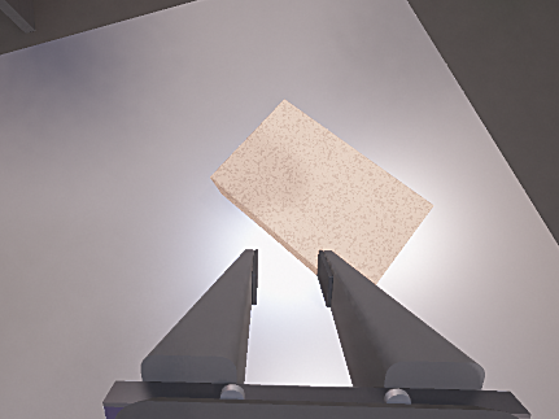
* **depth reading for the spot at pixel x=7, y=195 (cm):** 26.8
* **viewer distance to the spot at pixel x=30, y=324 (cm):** 24.2
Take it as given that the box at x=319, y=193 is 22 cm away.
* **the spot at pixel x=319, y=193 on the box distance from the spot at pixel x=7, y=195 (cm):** 32.3
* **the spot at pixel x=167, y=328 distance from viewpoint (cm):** 24.4
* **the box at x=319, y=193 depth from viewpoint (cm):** 22
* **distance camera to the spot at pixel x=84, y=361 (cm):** 23.7
